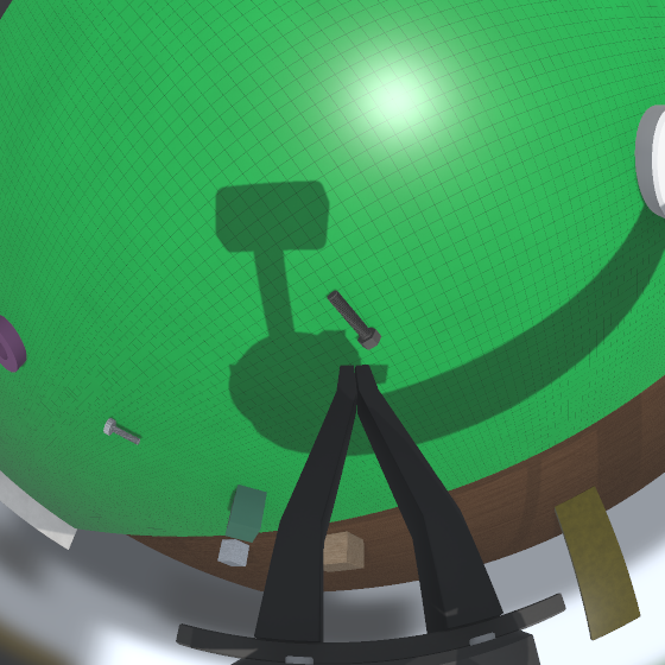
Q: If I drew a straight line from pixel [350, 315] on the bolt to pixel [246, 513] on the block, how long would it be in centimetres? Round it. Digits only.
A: 27
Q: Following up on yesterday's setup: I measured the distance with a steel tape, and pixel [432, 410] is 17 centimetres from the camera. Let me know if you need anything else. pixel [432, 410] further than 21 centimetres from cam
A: no
